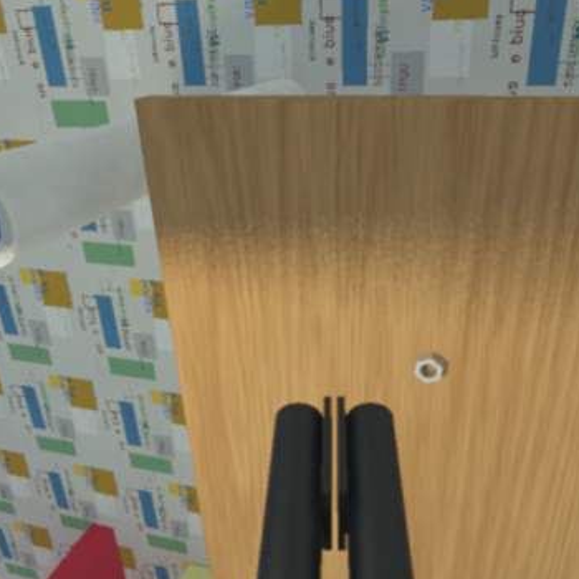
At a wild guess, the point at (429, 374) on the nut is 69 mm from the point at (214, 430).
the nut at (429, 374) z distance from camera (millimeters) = 424
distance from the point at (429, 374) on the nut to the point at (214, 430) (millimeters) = 215
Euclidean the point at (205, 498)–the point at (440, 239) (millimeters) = 361
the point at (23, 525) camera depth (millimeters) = 2153
